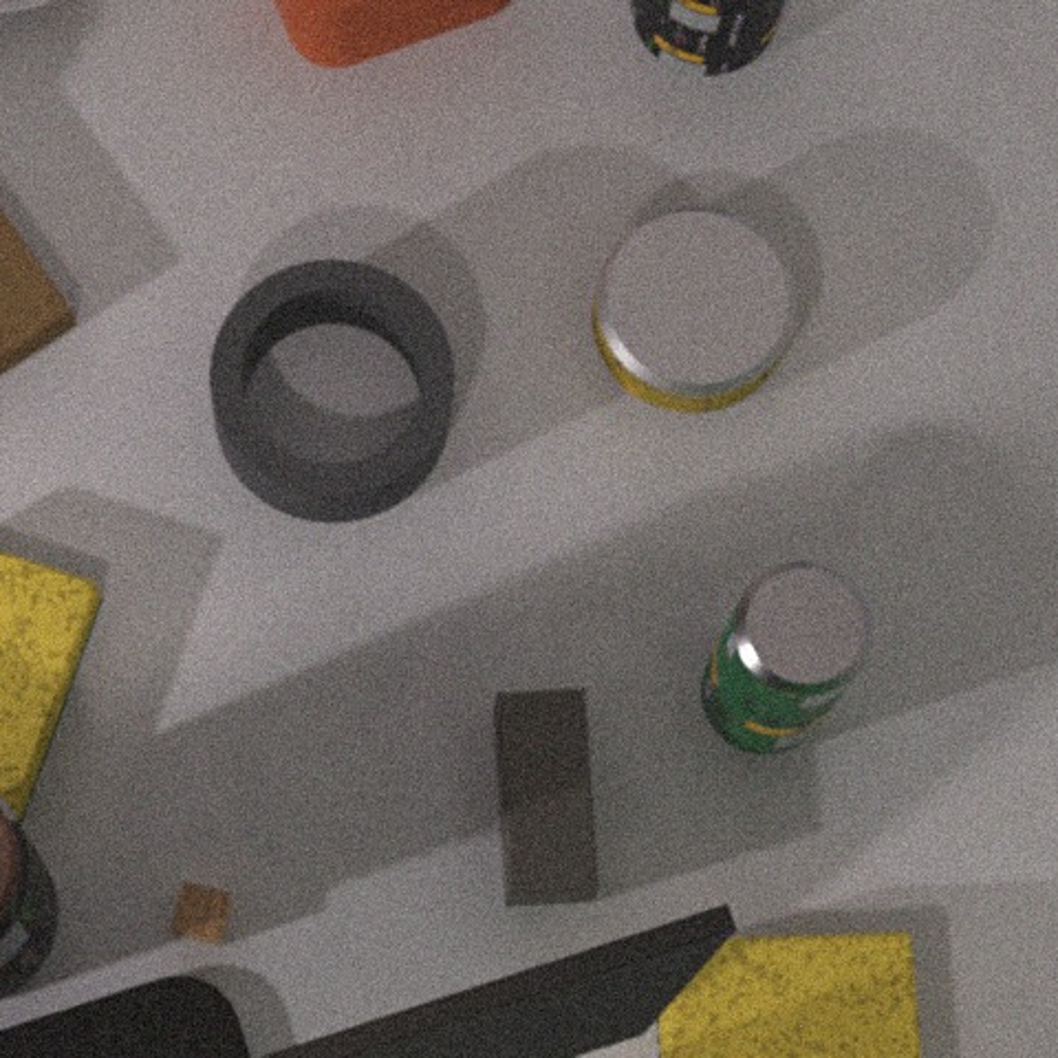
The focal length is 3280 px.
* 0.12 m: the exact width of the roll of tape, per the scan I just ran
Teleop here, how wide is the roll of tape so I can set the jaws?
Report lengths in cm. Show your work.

Actual size = 12.0 cm (from the question)
There's nothing to calculate: the width is 12.0 cm.
